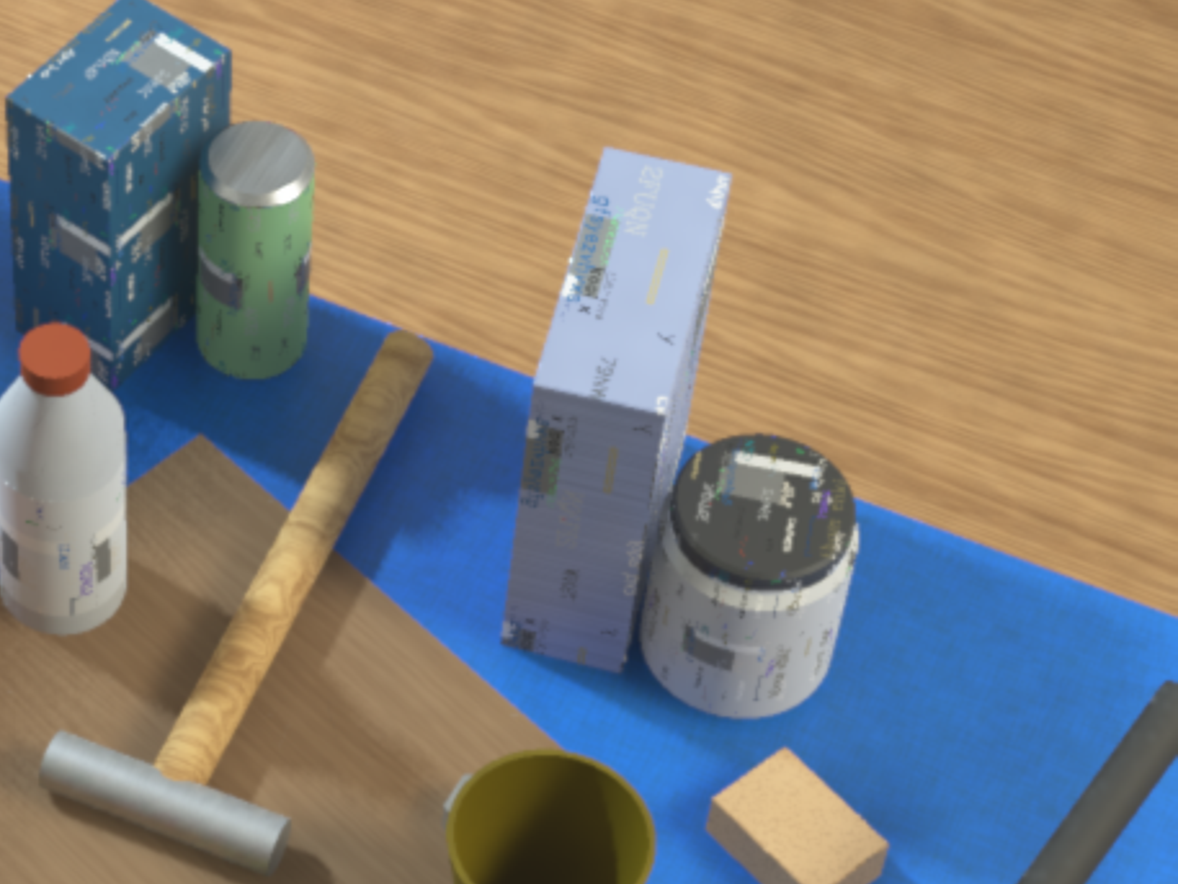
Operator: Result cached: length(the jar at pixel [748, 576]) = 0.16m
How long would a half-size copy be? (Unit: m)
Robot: 0.08
